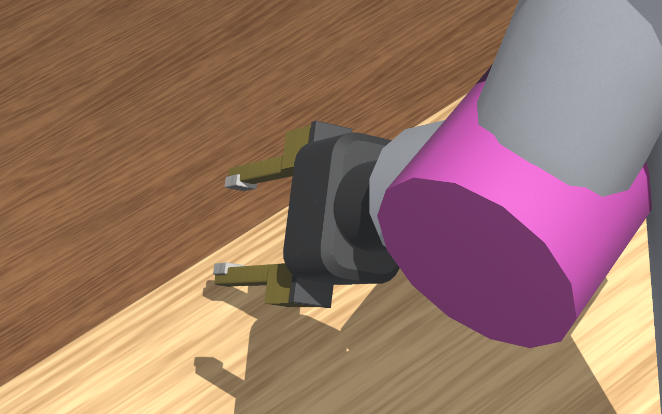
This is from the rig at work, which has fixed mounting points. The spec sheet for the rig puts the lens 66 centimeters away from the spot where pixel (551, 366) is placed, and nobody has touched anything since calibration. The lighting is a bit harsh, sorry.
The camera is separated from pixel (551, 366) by 66 centimeters.
